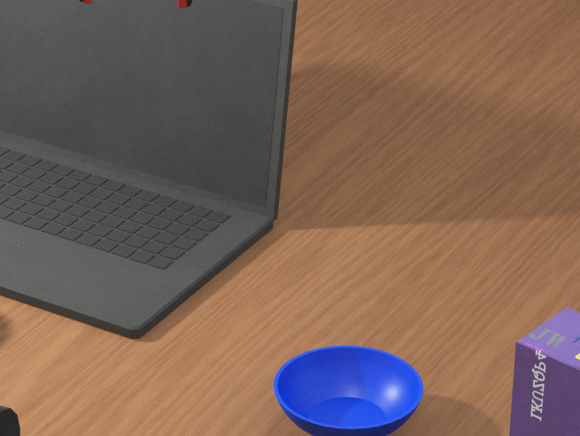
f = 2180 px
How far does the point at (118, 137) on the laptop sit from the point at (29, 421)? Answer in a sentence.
They're about 0.4 metres apart.

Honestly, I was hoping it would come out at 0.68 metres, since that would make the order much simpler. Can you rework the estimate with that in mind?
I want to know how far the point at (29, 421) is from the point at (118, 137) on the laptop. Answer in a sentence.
My estimate is 0.4 metres.

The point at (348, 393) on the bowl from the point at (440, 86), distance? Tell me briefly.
About 0.58 metres apart.

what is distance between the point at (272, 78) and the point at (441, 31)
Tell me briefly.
About 0.47 metres.

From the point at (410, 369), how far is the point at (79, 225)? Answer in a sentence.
They're about 0.39 metres apart.

